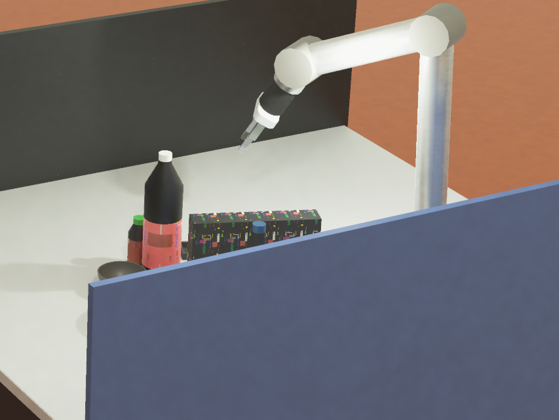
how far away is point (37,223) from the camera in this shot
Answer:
18 feet
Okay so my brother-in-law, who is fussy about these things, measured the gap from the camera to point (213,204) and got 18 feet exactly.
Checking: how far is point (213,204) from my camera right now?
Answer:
18 feet
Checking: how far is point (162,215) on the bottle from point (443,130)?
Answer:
2.1 feet
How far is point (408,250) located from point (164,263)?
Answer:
2.2 feet
